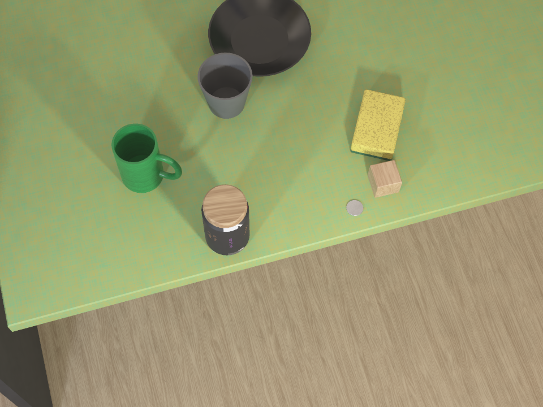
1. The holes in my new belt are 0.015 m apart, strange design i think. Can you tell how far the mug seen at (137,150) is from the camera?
1.41 m
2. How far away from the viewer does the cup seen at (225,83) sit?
1.47 m
